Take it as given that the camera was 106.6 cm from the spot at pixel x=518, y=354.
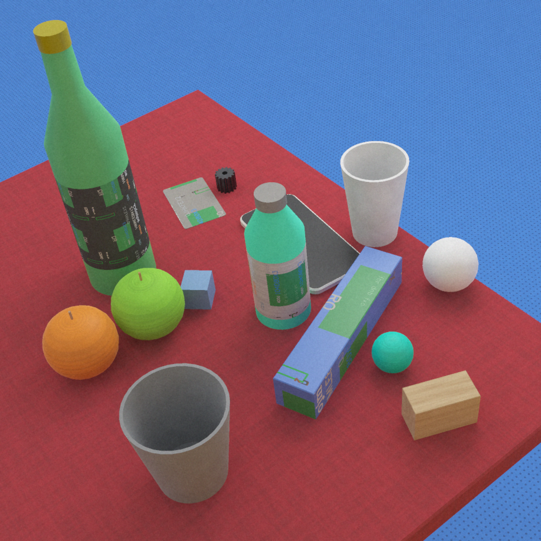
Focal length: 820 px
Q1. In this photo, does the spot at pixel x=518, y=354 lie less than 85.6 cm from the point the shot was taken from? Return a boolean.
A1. False

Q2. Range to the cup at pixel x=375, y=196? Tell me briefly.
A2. Depth: 115.6 cm.

